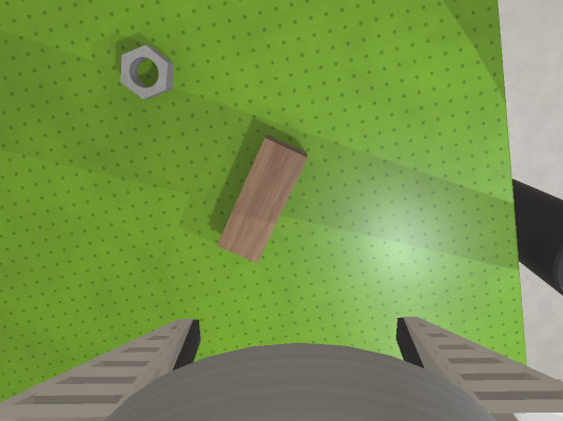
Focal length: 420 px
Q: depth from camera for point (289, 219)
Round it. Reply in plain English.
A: 42 centimetres from the camera.
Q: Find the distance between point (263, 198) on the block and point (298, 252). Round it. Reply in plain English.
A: Estimated: 8 centimetres.
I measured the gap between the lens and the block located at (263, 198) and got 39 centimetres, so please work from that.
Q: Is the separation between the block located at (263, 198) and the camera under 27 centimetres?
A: No
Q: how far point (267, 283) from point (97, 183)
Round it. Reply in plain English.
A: 20 centimetres
